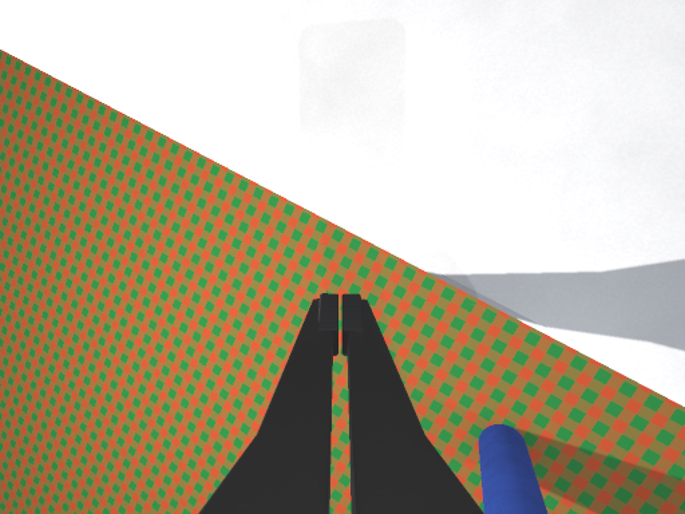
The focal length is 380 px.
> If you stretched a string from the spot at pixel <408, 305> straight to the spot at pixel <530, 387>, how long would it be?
Just about 280mm.
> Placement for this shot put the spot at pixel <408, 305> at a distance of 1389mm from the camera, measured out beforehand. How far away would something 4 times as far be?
That would be 5556mm.
